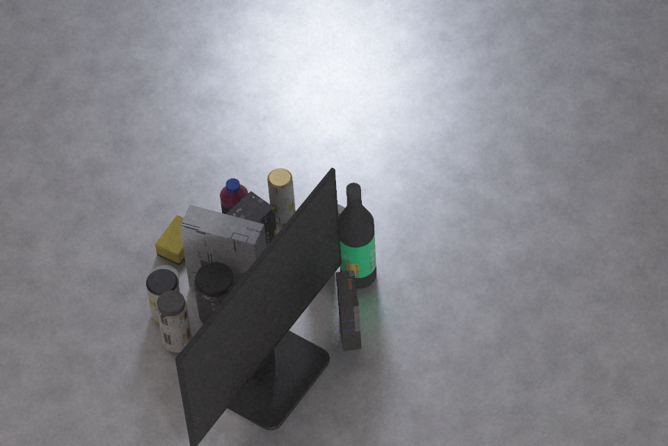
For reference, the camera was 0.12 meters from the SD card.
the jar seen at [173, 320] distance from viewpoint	5.03 meters.
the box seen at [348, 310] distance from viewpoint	5 meters.
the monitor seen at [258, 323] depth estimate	4.89 meters.
